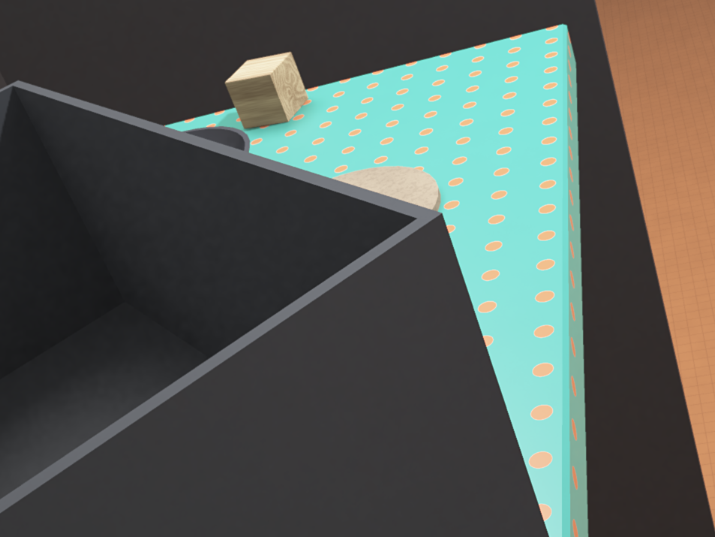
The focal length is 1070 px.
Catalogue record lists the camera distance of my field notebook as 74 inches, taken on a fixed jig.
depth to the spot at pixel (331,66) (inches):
36
